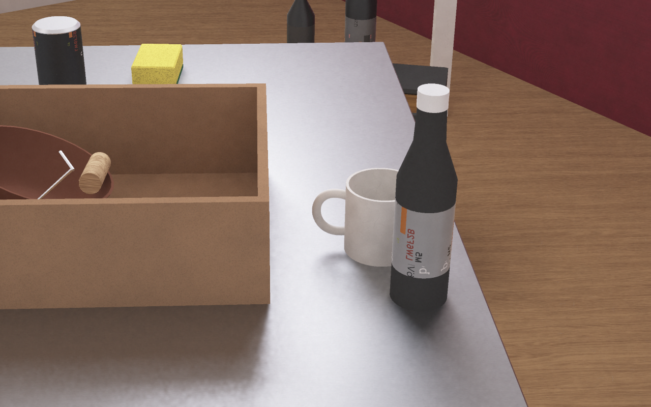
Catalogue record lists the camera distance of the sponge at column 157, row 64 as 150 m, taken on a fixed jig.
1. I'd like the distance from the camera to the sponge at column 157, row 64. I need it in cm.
That 150 m doesn't fit this picture. I'd estimate 153.5 cm.
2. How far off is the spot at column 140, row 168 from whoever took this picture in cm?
129.6 cm.
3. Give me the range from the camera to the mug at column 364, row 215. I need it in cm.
110 cm.
